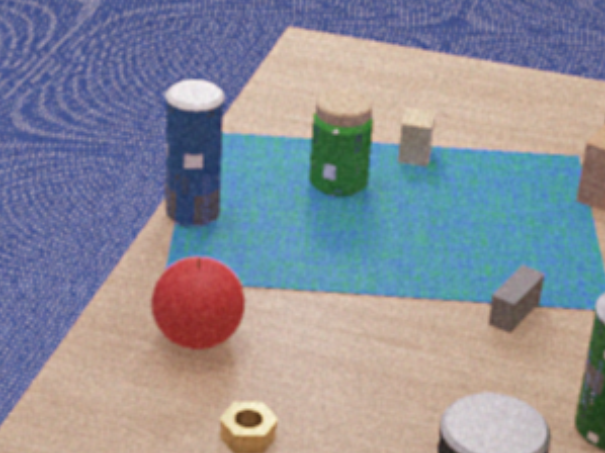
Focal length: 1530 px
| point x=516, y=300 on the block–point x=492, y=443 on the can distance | 0.2 meters |
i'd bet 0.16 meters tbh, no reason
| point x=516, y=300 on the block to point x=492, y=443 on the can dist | 0.2 meters |
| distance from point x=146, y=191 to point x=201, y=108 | 1.47 meters |
